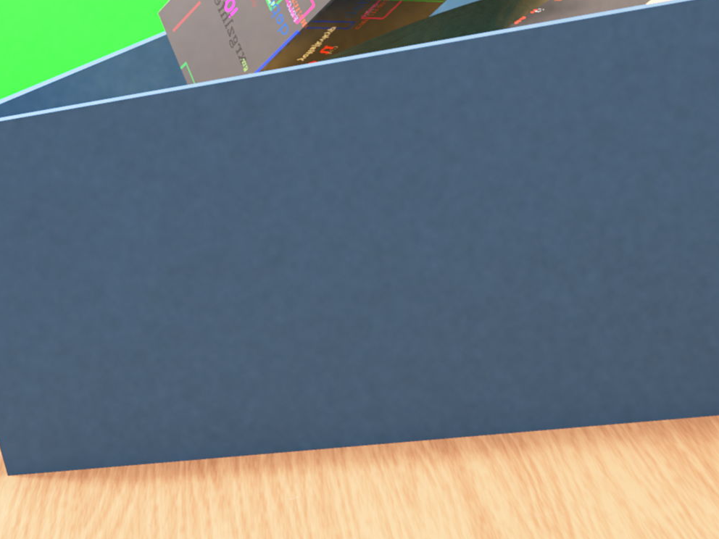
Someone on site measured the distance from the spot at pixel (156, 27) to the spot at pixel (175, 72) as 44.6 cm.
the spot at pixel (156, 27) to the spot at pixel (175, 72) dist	44.6 cm.
